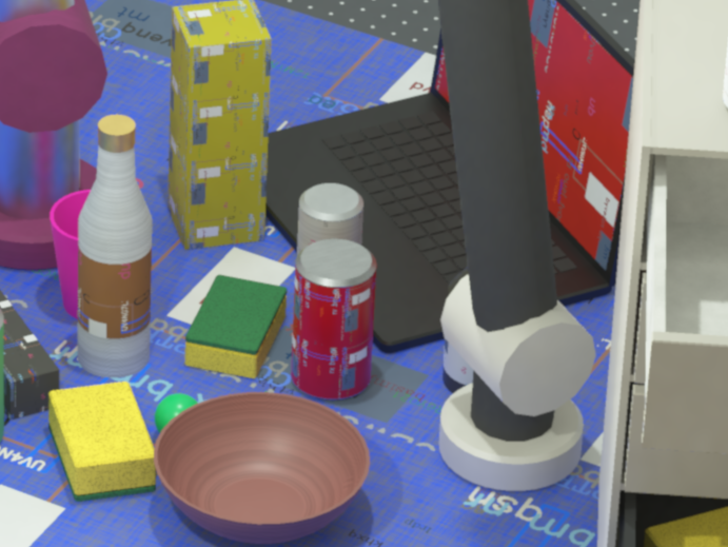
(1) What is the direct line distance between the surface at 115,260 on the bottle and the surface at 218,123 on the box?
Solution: 0.21 metres
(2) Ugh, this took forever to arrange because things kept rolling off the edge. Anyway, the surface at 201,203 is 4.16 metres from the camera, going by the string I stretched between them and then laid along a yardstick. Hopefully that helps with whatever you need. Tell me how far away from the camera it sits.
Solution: 4.16 metres
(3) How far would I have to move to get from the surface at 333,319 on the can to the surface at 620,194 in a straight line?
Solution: 0.3 metres
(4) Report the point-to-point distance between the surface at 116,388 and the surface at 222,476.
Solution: 0.12 metres
